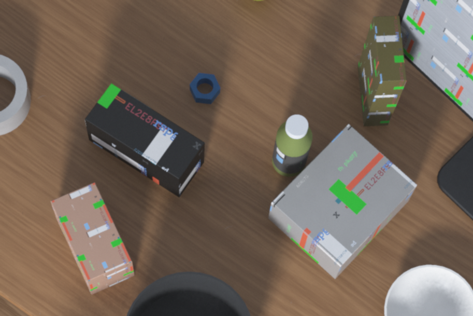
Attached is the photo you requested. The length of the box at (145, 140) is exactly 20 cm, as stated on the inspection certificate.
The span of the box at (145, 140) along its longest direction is 20 cm.
